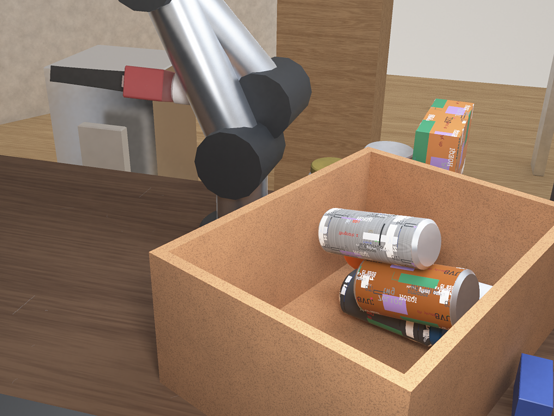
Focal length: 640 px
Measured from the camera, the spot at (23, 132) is 386.5 cm away.
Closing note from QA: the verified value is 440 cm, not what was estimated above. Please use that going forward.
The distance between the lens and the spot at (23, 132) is 440 cm.
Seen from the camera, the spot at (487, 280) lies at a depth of 96 cm.
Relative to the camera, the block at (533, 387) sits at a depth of 74 cm.
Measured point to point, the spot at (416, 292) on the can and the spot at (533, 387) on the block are 17.2 cm apart.
